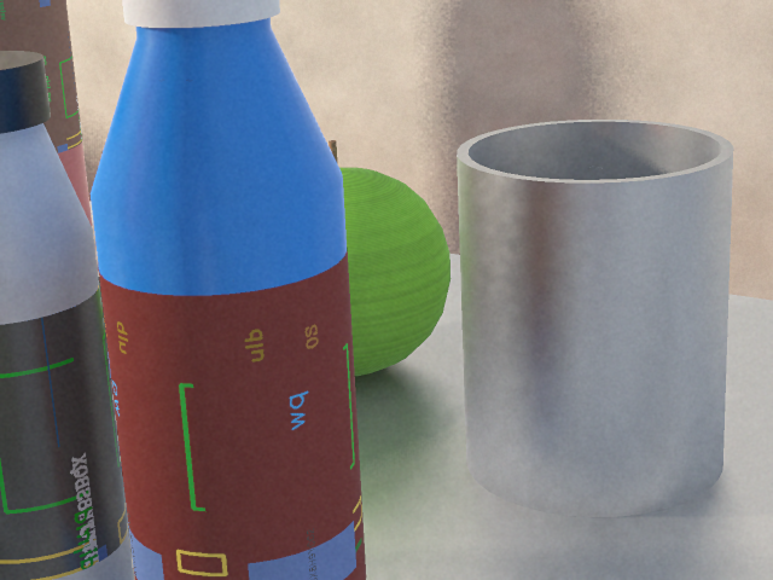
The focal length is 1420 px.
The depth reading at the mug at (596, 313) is 35 cm.
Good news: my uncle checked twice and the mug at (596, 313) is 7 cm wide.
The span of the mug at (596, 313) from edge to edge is 7 cm.
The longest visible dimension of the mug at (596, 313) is 11 cm.
